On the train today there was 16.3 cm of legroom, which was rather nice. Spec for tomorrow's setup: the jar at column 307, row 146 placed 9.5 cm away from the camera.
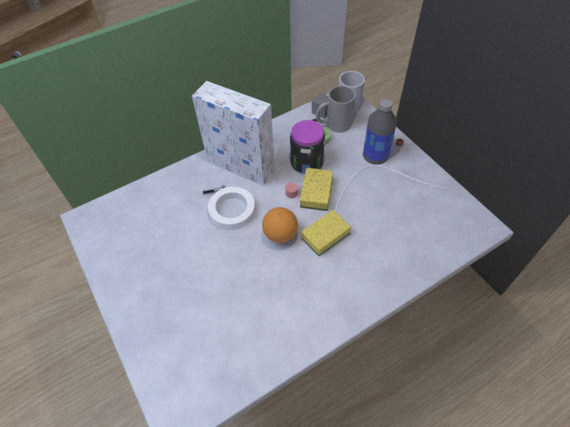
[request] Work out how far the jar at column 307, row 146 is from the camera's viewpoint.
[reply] approx. 109.1 cm
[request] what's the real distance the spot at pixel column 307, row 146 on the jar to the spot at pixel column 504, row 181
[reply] approx. 65.5 cm
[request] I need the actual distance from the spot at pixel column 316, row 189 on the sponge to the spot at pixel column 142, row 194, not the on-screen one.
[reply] approx. 43.4 cm
